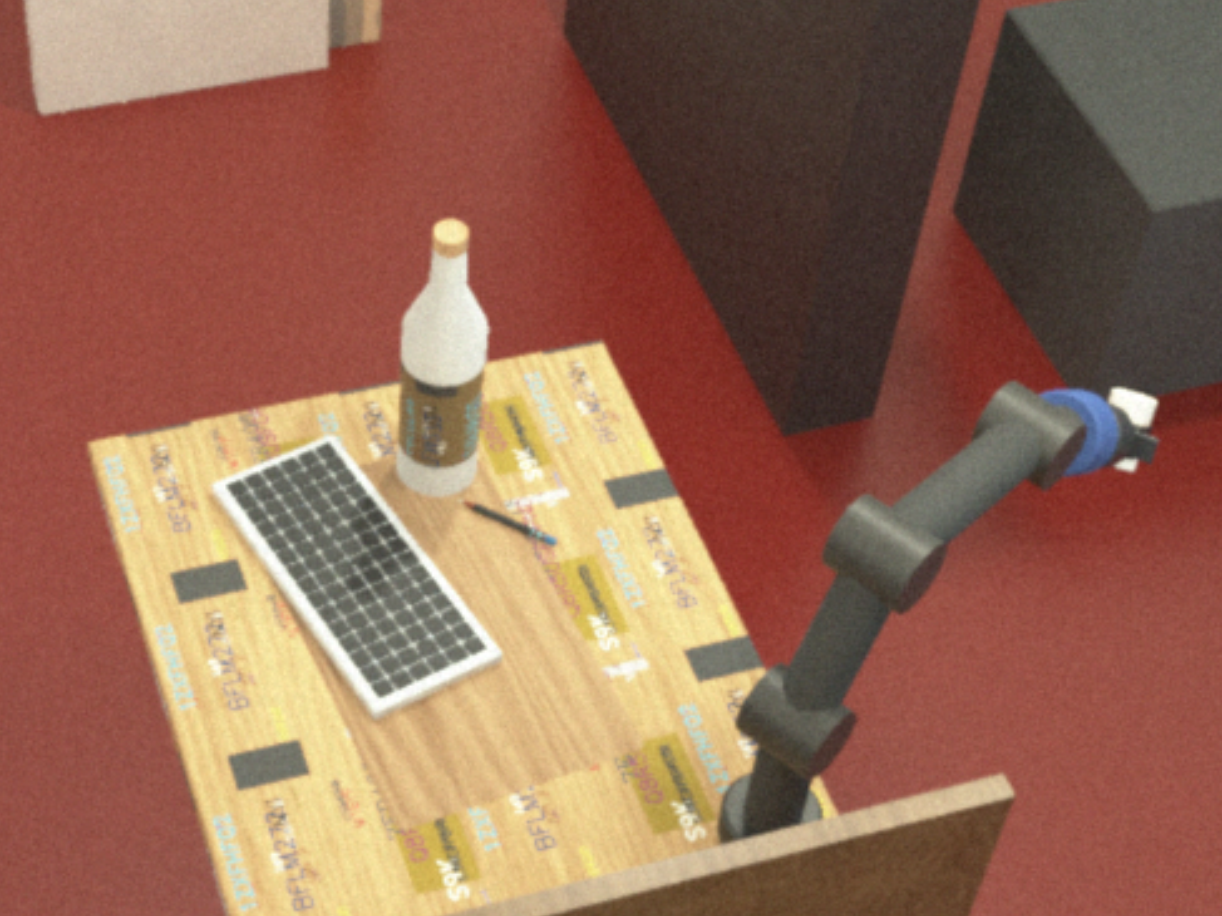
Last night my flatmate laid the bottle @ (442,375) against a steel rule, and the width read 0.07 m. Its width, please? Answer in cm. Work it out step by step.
Real size = 7.0 cm (your figure)
Answer: 7.0 cm
